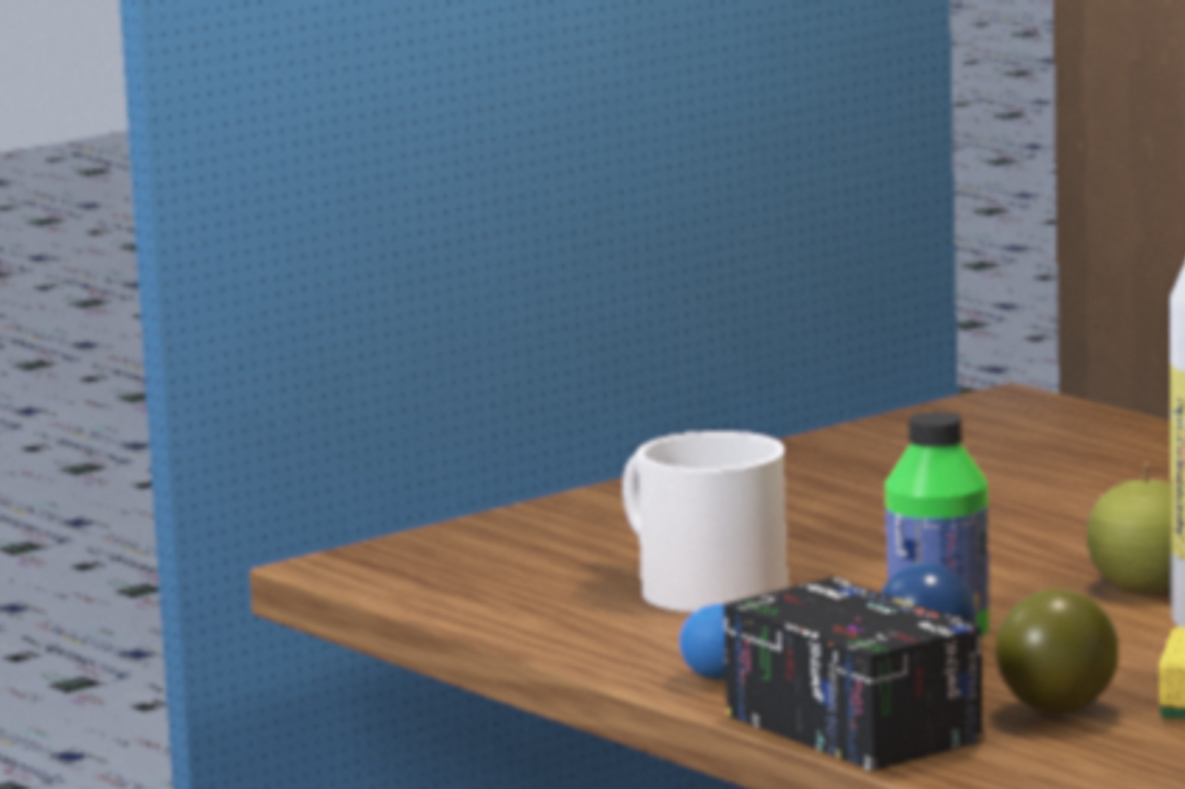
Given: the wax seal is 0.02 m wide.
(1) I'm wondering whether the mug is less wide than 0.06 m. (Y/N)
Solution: N
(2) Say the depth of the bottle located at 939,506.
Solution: 2.93 m
